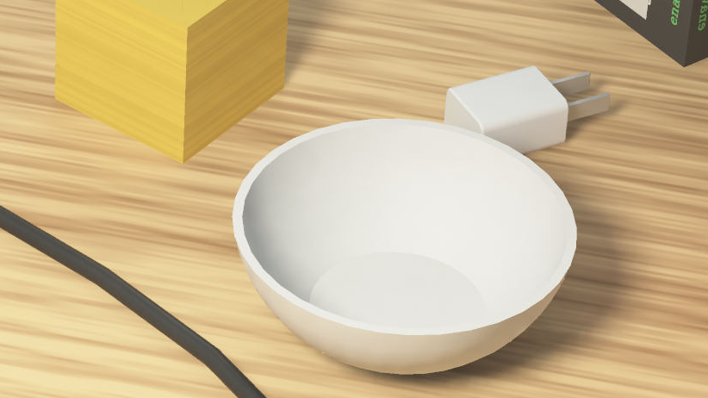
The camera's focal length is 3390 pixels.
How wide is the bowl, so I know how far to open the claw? I'd say 100 mm.
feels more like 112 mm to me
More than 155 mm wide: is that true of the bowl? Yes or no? no
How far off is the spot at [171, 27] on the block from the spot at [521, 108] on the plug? It comes to 119 mm.
